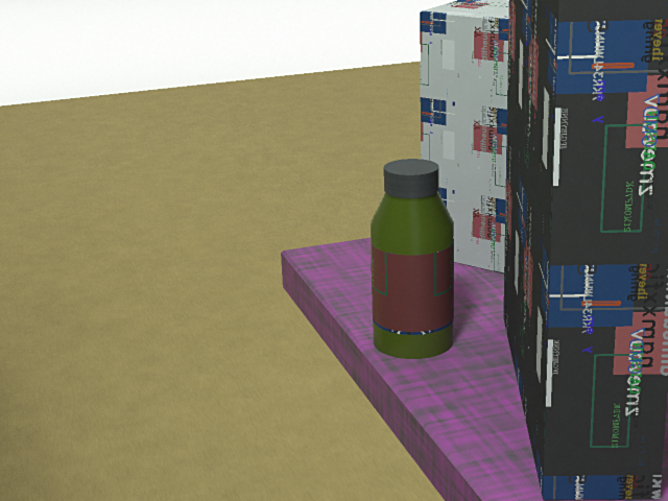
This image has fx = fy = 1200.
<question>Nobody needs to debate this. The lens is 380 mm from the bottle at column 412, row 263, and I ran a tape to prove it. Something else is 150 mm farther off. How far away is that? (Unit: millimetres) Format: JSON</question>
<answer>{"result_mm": 530}</answer>
